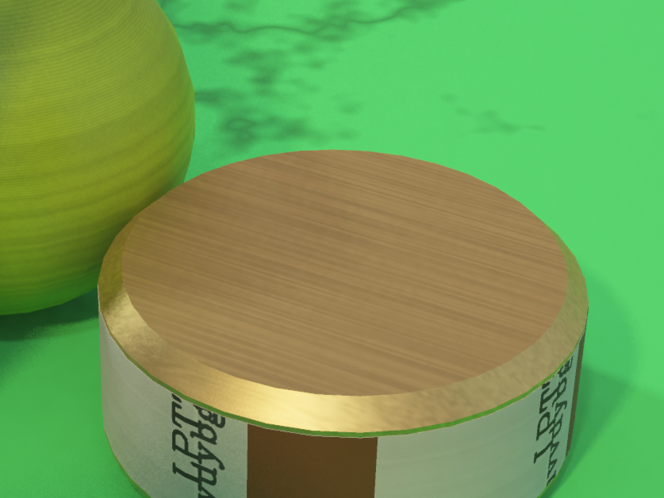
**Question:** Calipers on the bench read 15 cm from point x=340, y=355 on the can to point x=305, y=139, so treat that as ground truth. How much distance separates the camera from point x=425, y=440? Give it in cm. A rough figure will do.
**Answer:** about 34 cm

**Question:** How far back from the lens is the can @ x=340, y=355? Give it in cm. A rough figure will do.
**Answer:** about 35 cm

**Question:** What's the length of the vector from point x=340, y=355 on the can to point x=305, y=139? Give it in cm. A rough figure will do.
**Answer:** 15 cm

